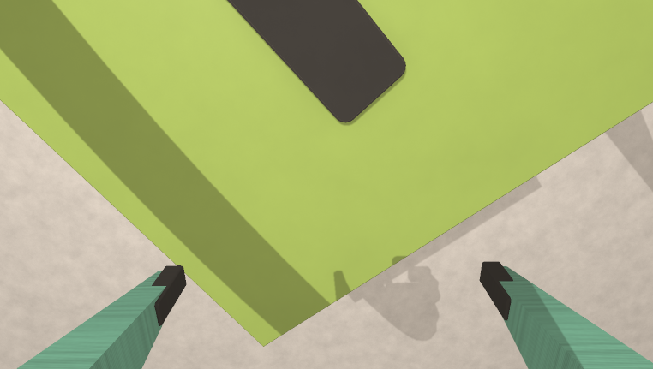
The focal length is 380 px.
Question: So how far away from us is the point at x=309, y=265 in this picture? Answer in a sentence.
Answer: I'd estimate 381mm.

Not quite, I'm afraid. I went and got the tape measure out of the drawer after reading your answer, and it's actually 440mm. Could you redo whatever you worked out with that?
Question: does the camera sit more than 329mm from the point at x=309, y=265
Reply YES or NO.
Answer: YES.

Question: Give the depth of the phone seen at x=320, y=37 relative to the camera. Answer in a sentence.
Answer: That's 341mm.

